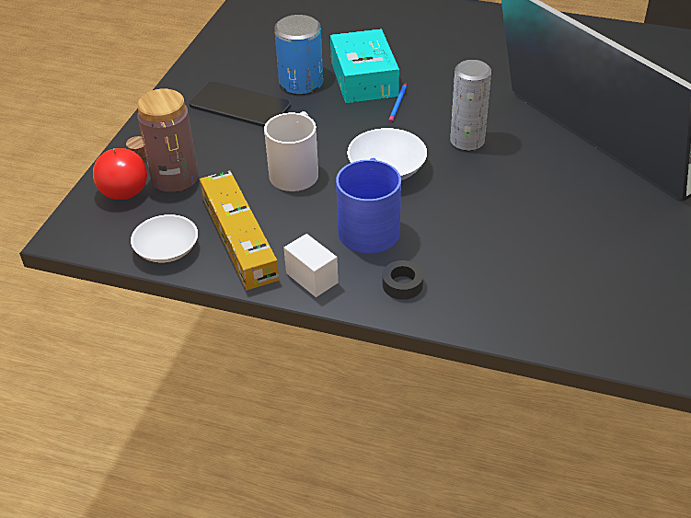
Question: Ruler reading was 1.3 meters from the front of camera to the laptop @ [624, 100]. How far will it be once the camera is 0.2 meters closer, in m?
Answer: 1.1 meters.

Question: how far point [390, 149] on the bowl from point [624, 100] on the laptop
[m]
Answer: 0.35 meters.

